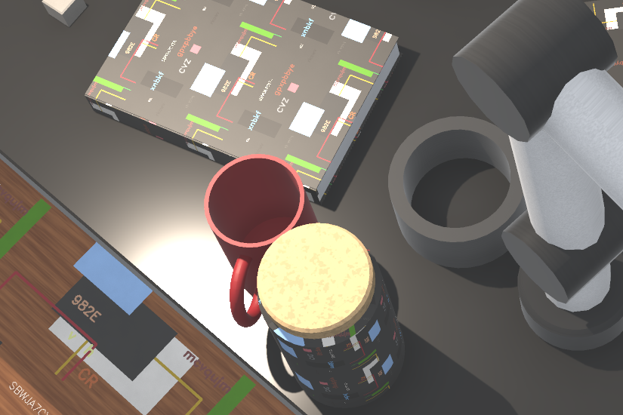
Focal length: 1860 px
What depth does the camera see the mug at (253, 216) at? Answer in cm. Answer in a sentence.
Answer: It's 134.5 cm away.
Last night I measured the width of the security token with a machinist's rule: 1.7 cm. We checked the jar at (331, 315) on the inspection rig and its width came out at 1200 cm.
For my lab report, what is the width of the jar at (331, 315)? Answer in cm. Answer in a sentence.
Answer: 1200 cm can't be right. It looks like about 7.7 cm.
